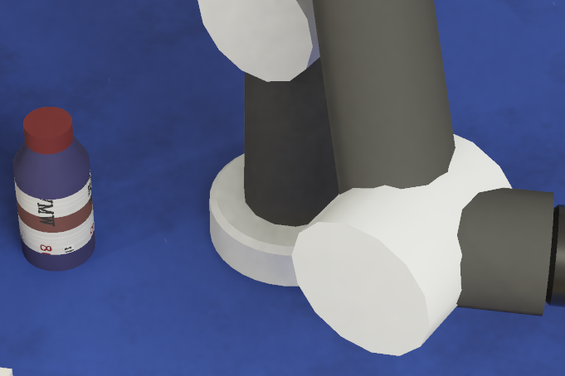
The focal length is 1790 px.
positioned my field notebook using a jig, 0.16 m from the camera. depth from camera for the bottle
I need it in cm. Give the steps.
Real size ≈ 4.6 cm
Endpoints: (16, 192), (90, 185)
Apparent size = √((90 - 16)² + (192 - 185)²) = 74 px
Depth = focal length × real size / apparent size = 1790 × 4.6 / 74 = 111.3 cm
